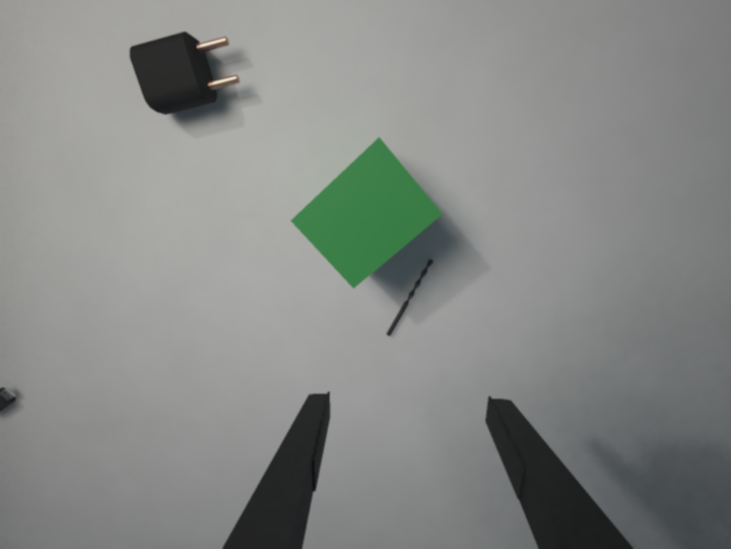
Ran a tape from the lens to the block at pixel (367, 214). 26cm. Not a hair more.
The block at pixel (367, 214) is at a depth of 26cm.
